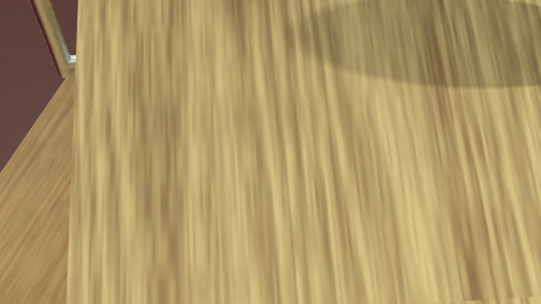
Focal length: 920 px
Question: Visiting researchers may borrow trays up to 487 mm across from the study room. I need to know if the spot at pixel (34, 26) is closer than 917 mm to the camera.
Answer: yes

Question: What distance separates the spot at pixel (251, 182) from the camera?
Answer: 330 mm

